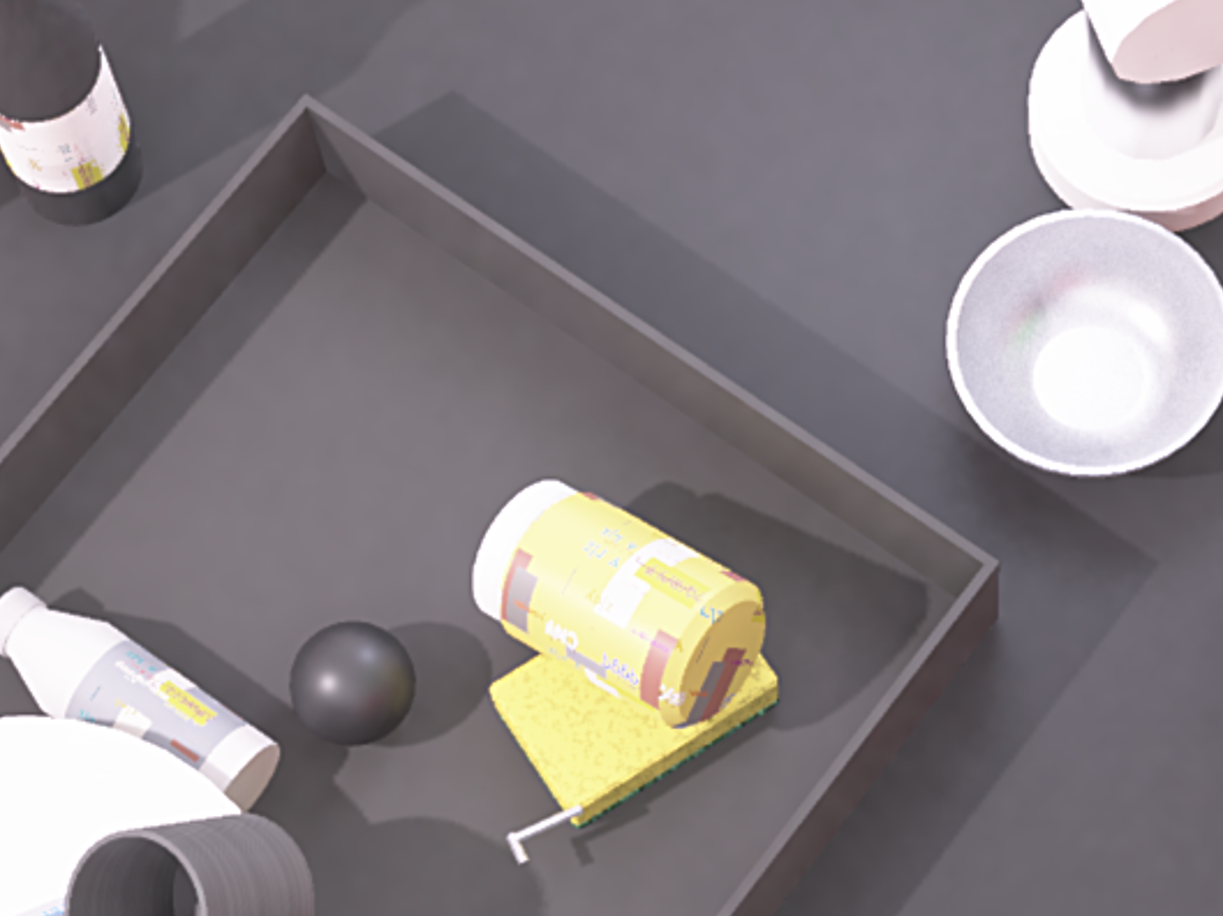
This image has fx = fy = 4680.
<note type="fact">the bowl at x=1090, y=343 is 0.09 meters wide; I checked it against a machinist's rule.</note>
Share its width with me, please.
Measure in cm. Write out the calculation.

Physical span = 9.0 cm, as given
Answer: 9.0 cm
